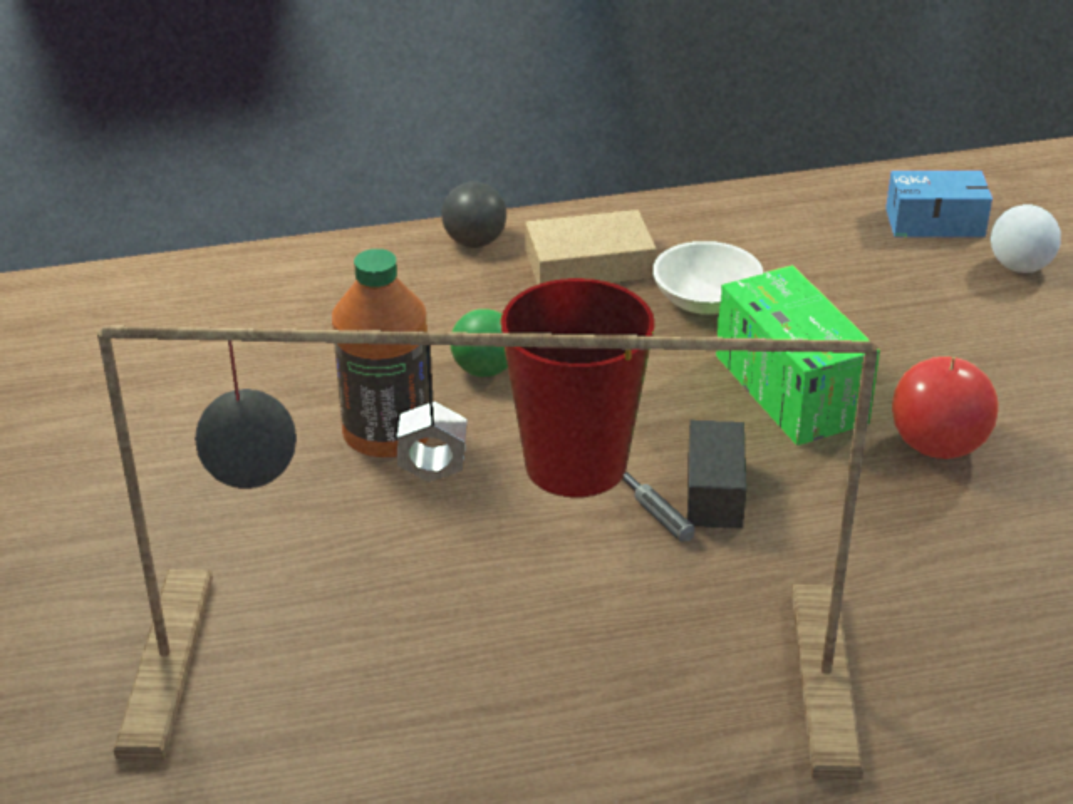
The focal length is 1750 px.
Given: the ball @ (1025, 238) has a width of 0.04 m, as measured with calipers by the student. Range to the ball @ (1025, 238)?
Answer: 1.05 m.
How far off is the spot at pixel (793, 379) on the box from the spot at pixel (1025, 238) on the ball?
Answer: 0.22 m.
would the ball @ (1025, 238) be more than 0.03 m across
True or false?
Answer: True.
